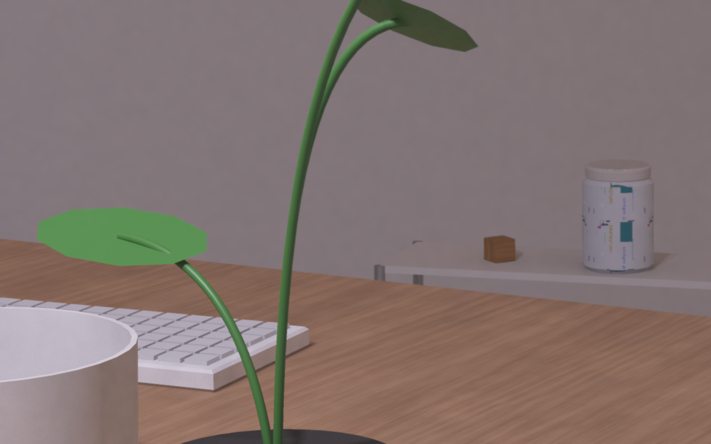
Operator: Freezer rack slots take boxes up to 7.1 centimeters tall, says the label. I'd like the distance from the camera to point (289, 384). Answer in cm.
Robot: Approximately 151.2 cm.
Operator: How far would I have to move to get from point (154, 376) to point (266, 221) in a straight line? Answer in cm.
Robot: Approximately 325.1 cm.
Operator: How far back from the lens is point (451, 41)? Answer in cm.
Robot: Approximately 93.2 cm.
